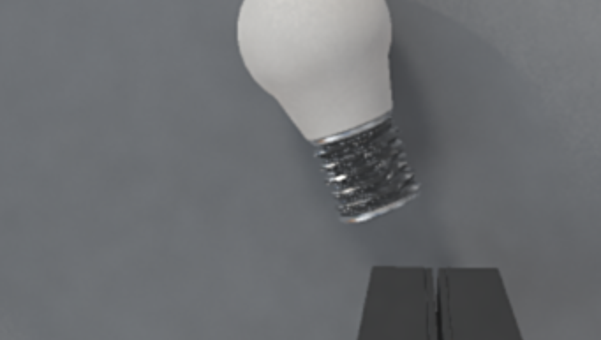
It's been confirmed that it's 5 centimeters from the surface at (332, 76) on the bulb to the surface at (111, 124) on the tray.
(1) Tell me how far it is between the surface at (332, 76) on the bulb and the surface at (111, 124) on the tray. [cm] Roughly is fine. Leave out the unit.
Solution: 5
